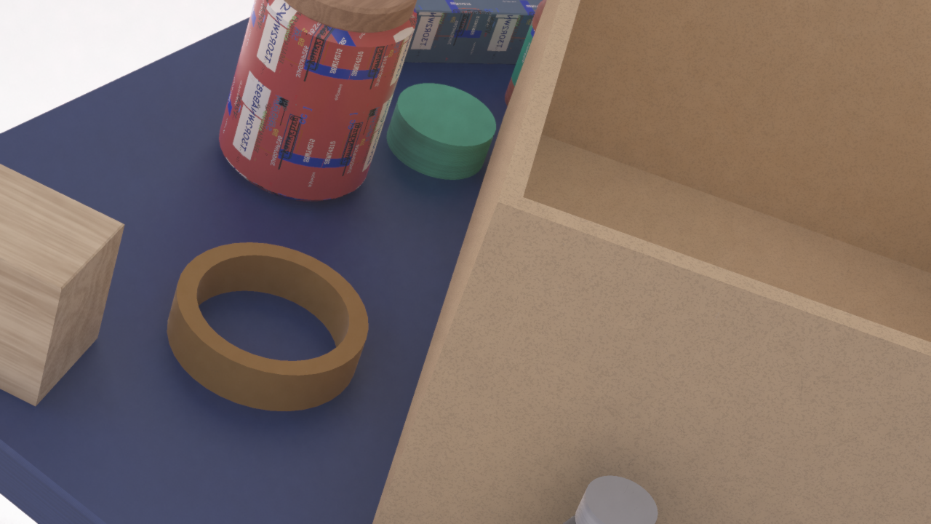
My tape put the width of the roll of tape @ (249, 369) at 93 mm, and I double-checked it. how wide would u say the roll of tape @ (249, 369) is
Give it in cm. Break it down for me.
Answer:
Actual size = 9.3 cm (from the question)
Answer: 9.3 cm
